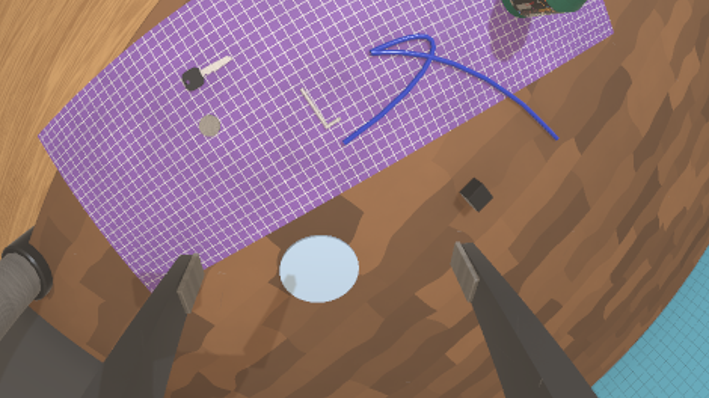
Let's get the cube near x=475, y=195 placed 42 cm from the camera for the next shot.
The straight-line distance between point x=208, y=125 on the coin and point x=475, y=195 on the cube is 28 cm.
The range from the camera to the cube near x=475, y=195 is 36 cm.
